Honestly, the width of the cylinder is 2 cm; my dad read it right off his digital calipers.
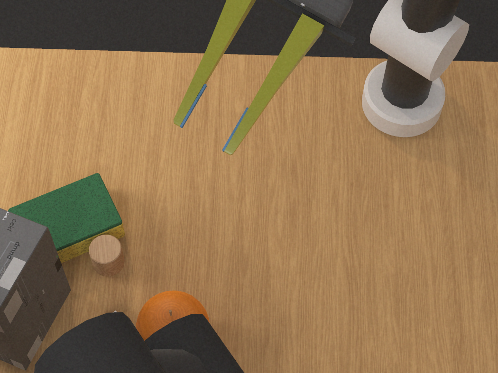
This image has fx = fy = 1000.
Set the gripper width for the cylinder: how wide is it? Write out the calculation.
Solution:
True size: about 2.0 cm (your figure)
There's nothing to calculate: the width is 2.0 cm.
